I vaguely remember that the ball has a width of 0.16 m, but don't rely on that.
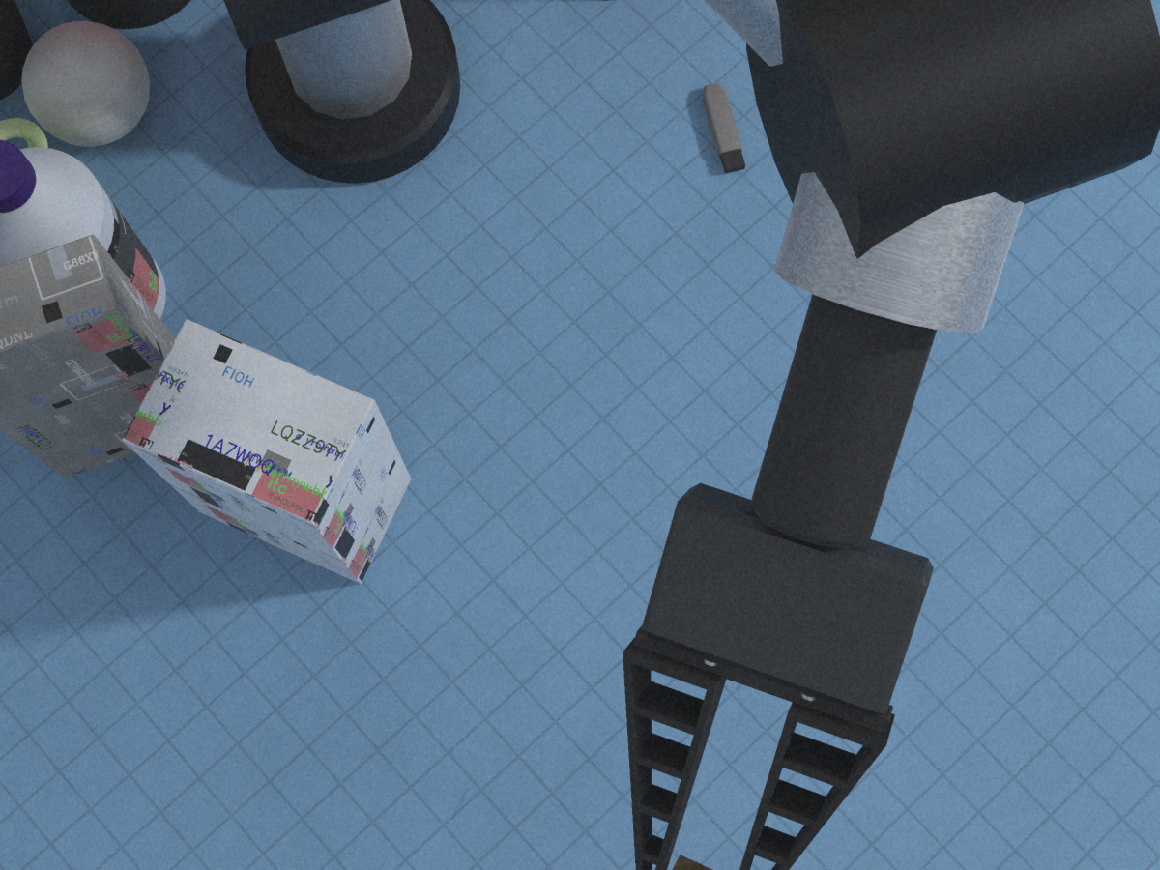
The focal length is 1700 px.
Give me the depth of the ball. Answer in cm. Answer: 89.1 cm
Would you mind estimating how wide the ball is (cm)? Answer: 6.5 cm
